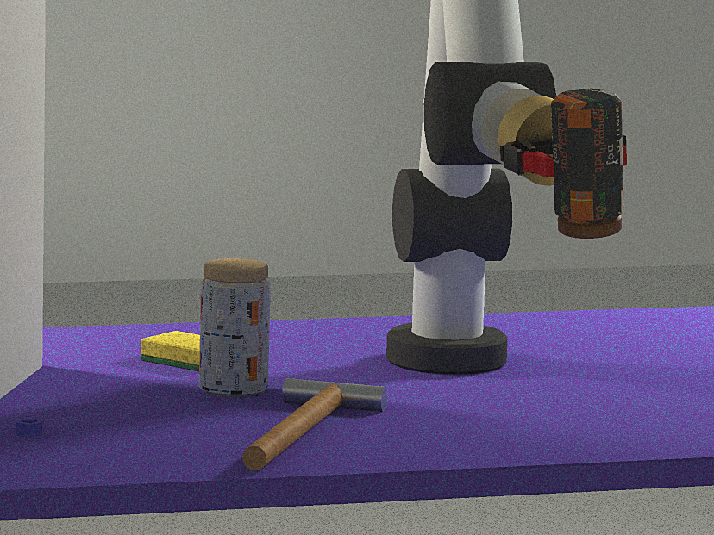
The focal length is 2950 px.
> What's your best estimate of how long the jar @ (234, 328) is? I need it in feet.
0.5
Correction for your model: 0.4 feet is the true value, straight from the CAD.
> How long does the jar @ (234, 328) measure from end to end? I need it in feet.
0.4
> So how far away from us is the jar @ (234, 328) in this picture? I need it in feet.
8.4
